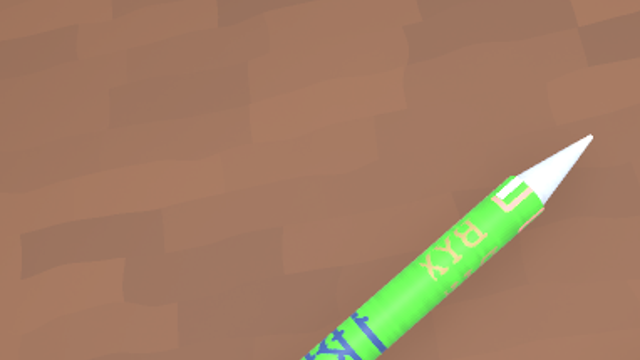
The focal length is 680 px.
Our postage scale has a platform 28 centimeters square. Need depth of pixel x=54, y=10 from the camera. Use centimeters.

About 18.5 centimeters from the camera.

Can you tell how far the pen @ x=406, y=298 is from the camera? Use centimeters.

The pen @ x=406, y=298 sits about 12.7 centimeters away.

